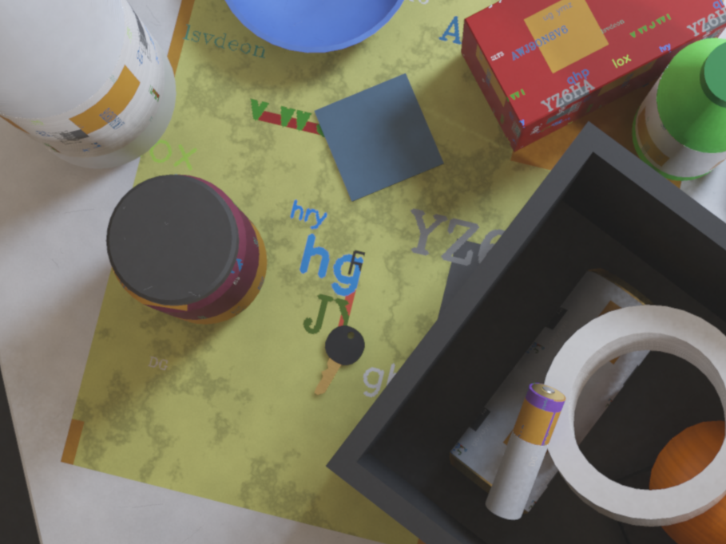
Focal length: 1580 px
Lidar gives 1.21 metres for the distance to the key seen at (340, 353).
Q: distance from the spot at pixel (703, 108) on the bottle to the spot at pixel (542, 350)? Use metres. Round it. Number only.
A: 0.22
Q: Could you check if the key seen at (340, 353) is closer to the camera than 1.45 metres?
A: yes
